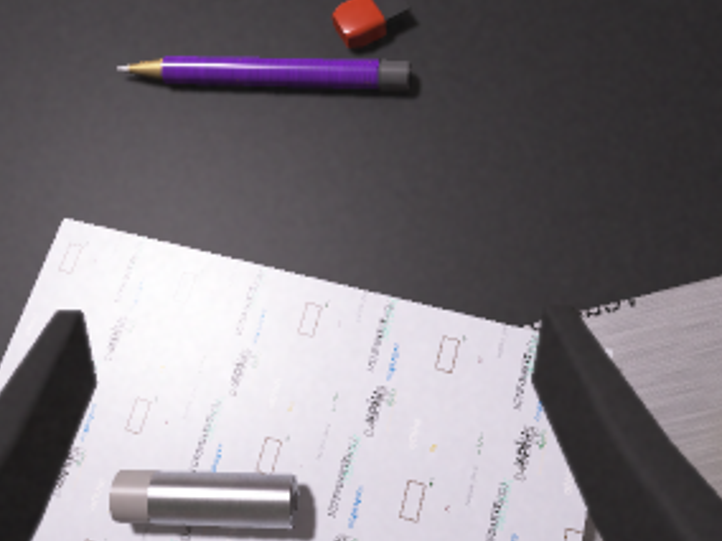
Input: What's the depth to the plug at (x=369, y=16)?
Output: 331 millimetres.
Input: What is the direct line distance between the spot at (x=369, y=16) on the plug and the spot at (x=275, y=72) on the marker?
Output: 51 millimetres.
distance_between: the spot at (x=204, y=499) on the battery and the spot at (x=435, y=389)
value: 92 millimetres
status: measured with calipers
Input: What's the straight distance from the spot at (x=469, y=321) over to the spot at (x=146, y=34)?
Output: 218 millimetres.
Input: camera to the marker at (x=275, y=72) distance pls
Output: 326 millimetres.
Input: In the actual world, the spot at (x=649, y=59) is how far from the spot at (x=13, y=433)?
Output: 322 millimetres.
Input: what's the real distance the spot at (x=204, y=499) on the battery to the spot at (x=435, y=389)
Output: 92 millimetres.
